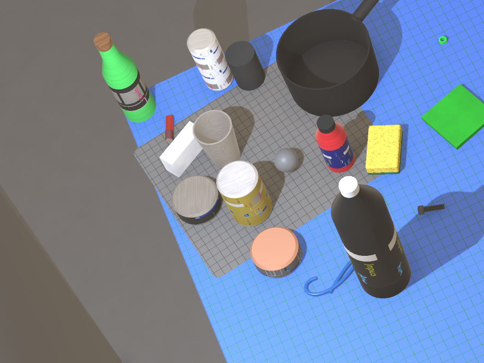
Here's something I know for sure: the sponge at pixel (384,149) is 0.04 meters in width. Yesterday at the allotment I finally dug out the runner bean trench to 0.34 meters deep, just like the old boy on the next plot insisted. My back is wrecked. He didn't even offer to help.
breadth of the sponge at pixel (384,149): 0.04 meters.
